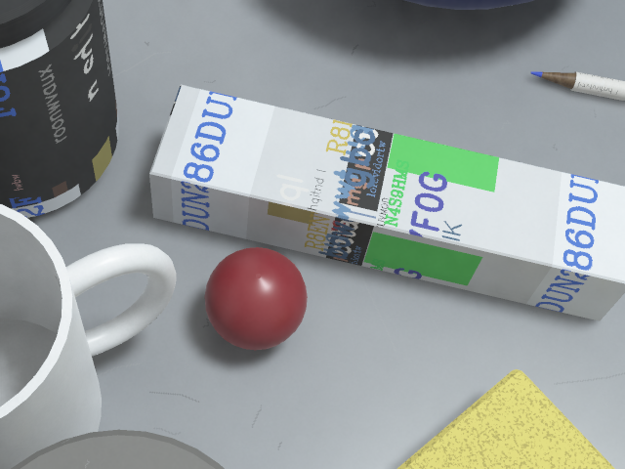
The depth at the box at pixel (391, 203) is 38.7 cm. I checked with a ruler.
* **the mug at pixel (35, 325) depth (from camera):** 38.3 cm.
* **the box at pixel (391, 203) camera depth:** 38.7 cm.
